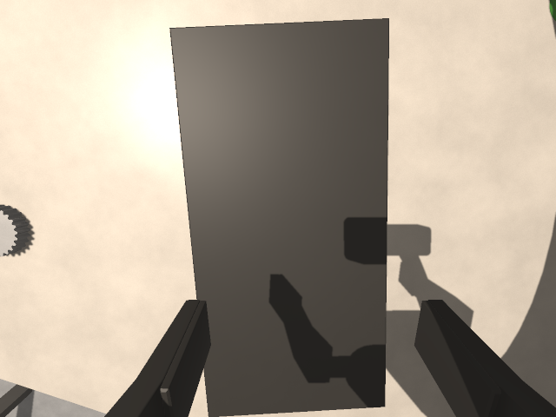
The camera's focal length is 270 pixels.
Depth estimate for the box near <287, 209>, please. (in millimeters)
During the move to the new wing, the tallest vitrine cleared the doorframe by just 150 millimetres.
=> It's roughly 162 millimetres from the lens.
